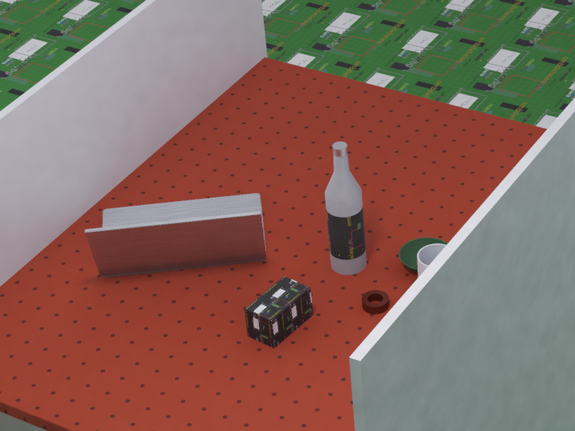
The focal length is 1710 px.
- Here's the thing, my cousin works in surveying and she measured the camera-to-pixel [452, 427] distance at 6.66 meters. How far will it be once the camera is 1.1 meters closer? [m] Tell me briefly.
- That comes to 5.56 meters.
